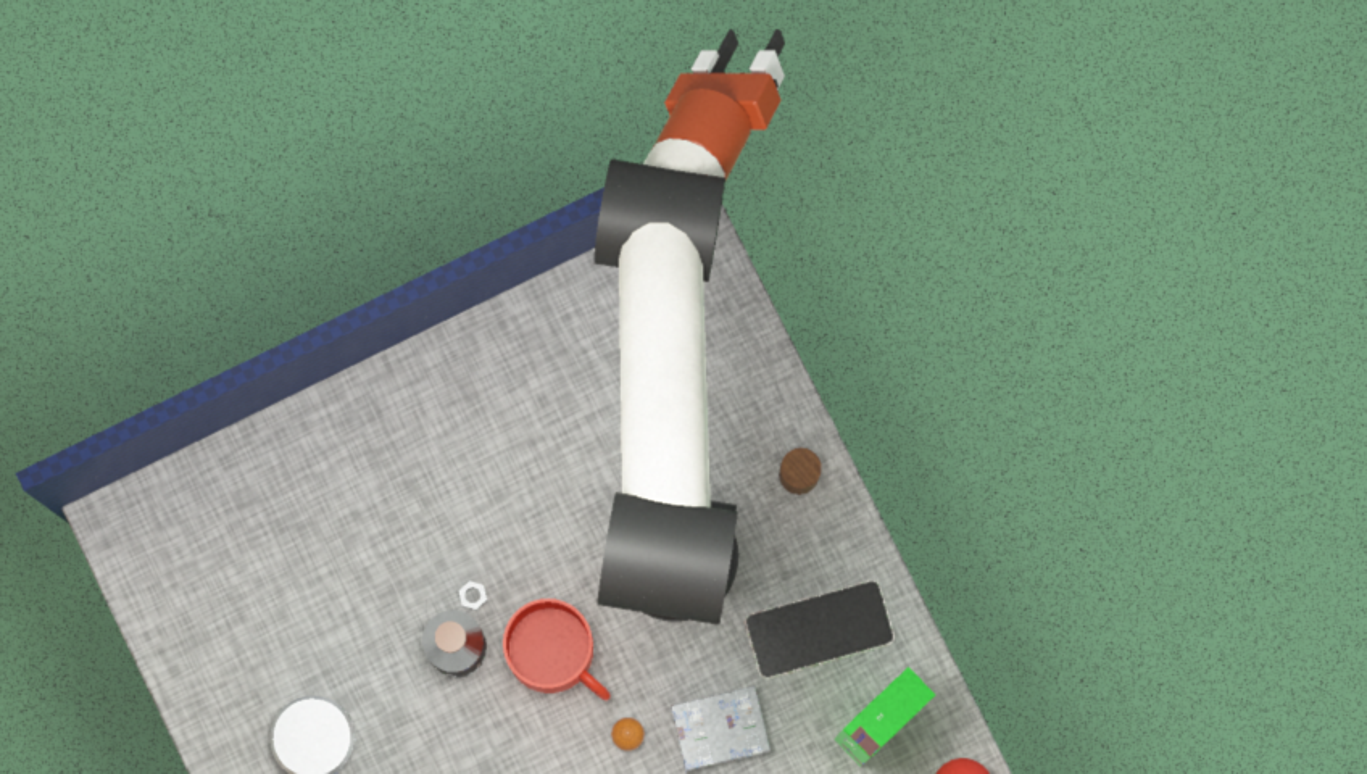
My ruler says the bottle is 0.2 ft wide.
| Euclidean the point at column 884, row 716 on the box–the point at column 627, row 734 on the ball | 0.9 ft |
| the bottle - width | 0.2 ft |
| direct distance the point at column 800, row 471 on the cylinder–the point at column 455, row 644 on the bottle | 1.2 ft |
